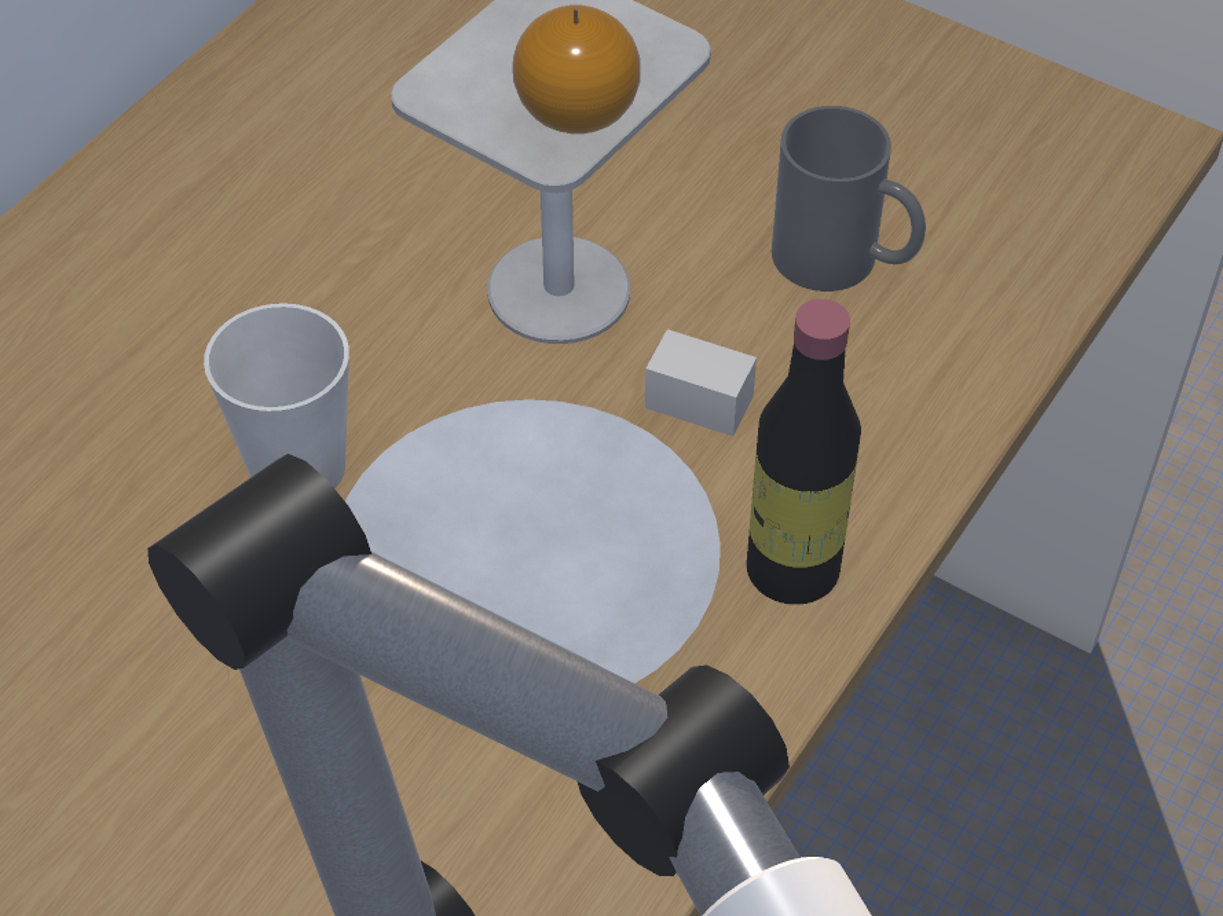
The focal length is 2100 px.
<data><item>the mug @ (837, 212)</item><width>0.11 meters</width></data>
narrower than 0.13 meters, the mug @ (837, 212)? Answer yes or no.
yes
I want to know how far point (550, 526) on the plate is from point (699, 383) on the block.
Measured in 3D, the distance from point (550, 526) on the plate to point (699, 383) on the block is 0.16 meters.
